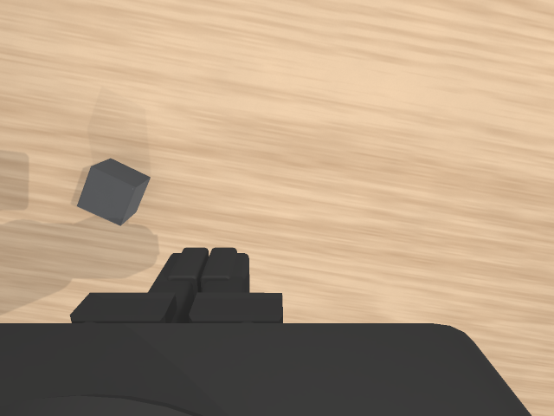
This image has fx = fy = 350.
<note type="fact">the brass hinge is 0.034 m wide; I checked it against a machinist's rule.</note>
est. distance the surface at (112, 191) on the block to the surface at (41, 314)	0.158 m
